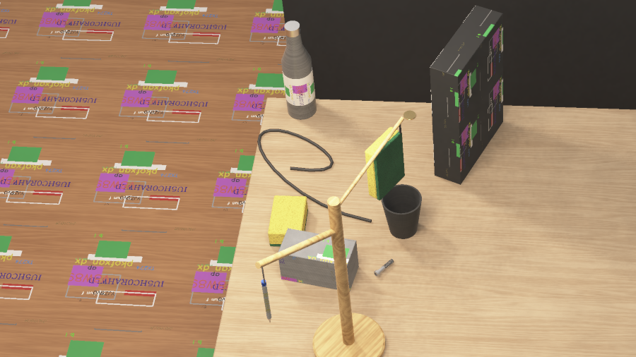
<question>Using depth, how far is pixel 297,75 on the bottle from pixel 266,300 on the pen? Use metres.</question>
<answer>about 0.73 meters</answer>
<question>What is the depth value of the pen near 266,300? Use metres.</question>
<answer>about 2.61 meters</answer>
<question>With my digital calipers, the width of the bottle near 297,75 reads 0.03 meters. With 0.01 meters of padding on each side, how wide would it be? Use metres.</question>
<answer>0.05 meters</answer>
